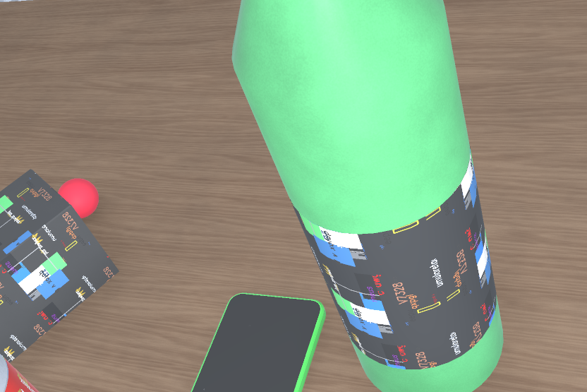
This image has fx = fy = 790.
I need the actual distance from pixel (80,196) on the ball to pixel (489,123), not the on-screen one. 32 cm
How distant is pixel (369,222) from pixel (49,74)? 57.1 cm
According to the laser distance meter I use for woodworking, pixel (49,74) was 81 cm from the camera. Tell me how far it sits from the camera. 81 cm
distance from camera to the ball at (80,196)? 62.1 cm
